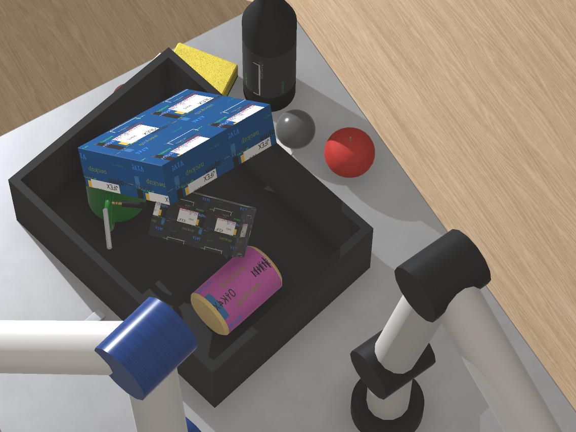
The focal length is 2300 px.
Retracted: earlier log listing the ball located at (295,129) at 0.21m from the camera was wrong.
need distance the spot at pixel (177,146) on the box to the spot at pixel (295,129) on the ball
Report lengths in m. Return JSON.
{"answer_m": 0.27}
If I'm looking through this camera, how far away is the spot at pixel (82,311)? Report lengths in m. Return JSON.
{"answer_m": 3.16}
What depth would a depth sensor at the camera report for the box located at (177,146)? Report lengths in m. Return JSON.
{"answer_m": 3.02}
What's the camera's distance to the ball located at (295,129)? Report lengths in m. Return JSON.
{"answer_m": 3.23}
